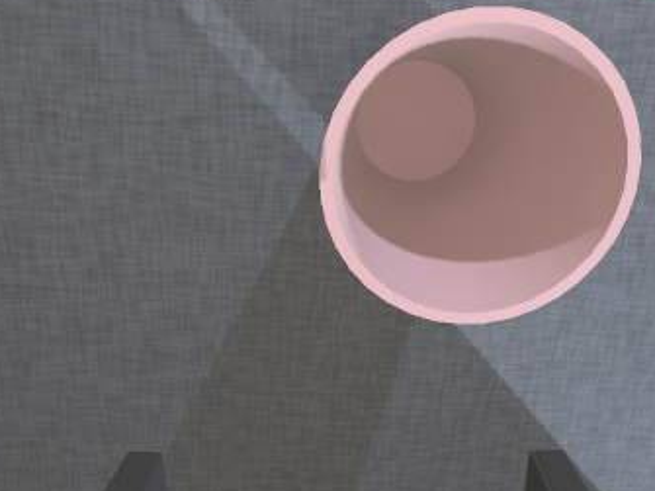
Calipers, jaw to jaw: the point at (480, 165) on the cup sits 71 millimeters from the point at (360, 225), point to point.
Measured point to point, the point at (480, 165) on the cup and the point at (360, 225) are 71 millimeters apart.
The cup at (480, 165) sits 198 millimeters from the camera.
